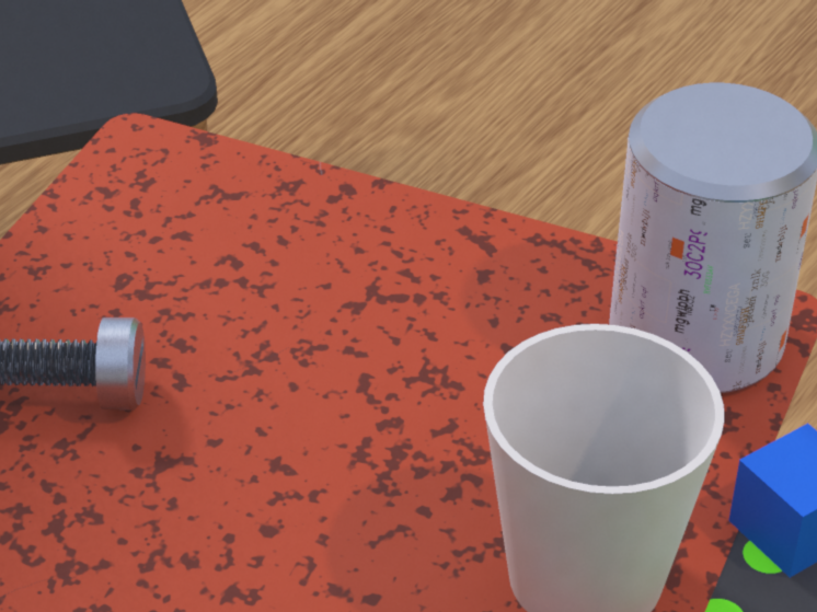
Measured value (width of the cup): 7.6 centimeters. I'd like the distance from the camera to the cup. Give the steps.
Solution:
Real size ≈ 7.6 cm, as given
Edge pixels: (488, 438), (690, 514)
Size in pixels = √((690 − 488)² + (514 − 438)²) = 216 px
Focal length ≈ 1900 px
Distance = focal length × real size ÷ size in pixels = 1900 × 7.6 ÷ 216 = 66.9 cm
